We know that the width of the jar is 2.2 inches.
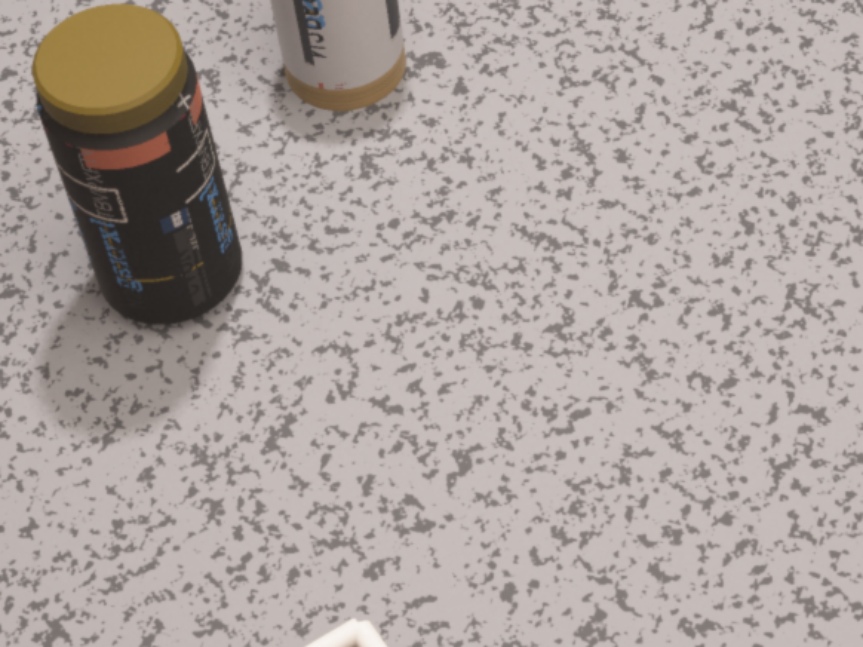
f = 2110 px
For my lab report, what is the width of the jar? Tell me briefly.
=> 2.2 inches, going by the figure you gave.
